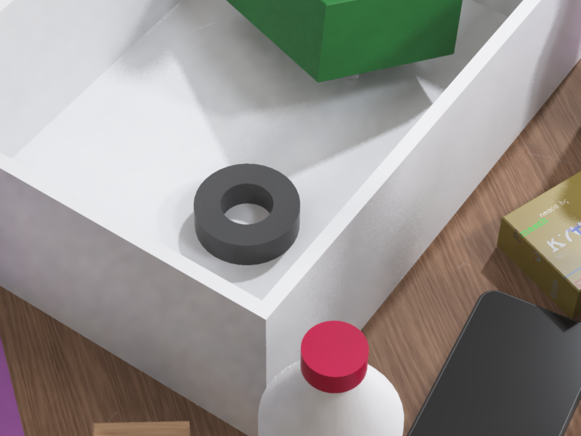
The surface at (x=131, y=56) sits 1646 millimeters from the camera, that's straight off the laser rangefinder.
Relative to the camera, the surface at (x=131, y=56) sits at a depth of 1646 millimeters.
